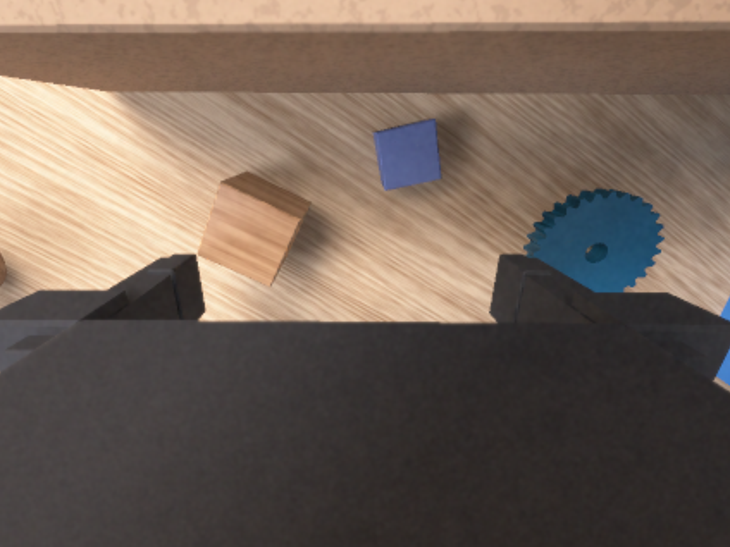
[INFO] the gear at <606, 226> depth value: 0.14 m
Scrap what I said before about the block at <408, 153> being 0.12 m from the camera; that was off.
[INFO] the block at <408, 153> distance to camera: 0.11 m
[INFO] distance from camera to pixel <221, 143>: 0.13 m
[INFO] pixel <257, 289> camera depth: 0.15 m
